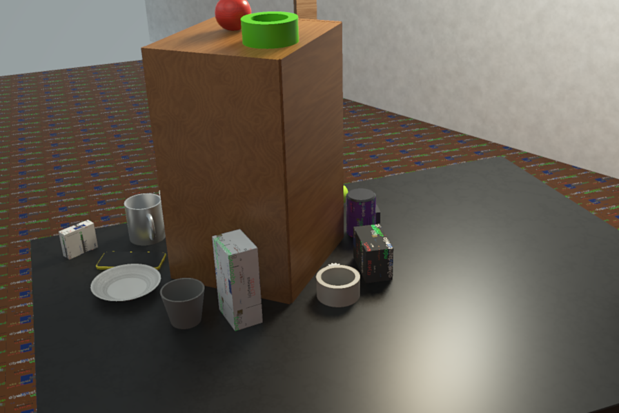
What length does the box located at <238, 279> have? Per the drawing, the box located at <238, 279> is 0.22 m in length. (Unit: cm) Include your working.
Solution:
True size = 22.0 cm, as given
So the length is 22.0 cm.
